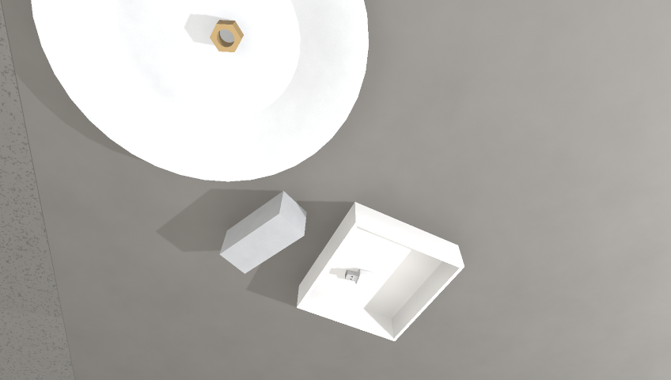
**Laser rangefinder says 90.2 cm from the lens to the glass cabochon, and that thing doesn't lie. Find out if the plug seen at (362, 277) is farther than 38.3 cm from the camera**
Yes

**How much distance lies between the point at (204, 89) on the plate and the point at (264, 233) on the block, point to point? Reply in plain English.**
Measured in 3D, the distance from the point at (204, 89) on the plate to the point at (264, 233) on the block is 12.9 cm.

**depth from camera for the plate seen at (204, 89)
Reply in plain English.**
The camera sees the plate seen at (204, 89) at a depth of 35.5 cm.

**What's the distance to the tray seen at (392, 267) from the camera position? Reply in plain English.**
The tray seen at (392, 267) is at a depth of 46.3 cm.

